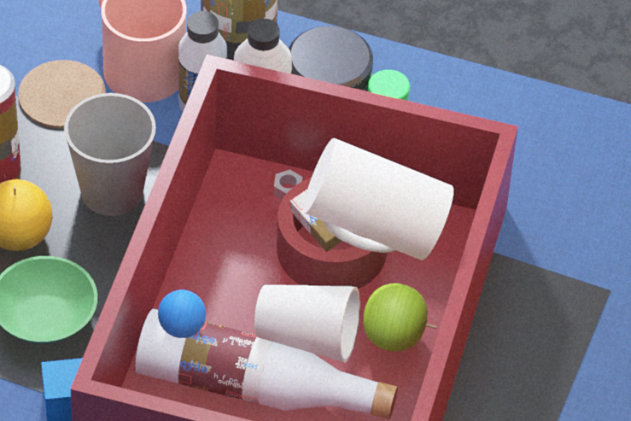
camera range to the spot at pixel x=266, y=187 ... 2.7 m
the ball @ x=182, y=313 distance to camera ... 2.5 m
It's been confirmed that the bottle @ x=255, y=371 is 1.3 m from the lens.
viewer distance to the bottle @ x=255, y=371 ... 1.3 m
